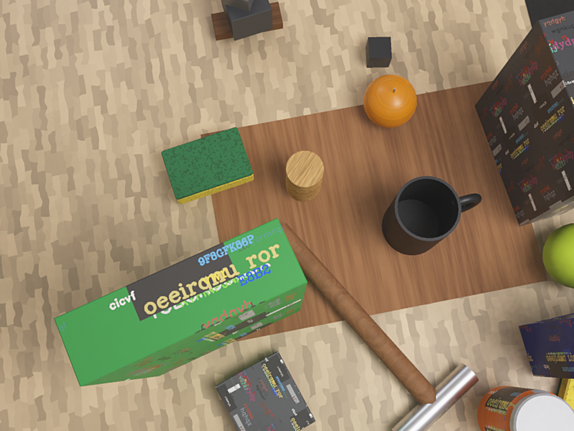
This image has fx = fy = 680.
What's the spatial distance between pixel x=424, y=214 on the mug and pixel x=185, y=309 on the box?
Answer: 40.9 cm.
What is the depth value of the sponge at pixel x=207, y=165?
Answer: 80.3 cm.
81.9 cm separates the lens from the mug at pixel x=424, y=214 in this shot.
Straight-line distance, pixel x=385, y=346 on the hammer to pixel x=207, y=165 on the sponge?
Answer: 29.4 cm.
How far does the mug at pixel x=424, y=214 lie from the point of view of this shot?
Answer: 81.9 cm.
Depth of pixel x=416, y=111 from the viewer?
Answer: 85 cm.
